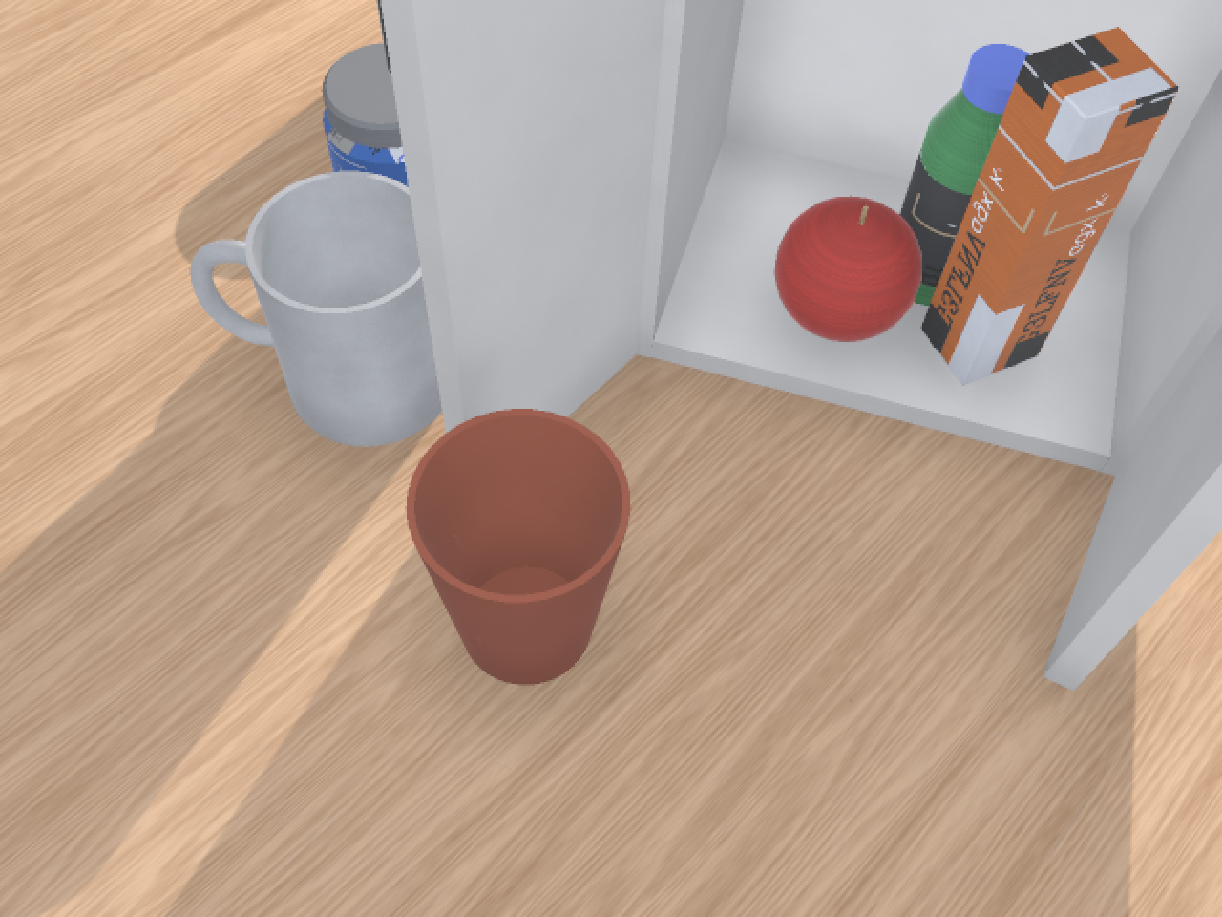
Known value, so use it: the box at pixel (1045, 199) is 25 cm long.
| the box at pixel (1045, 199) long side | 25 cm |
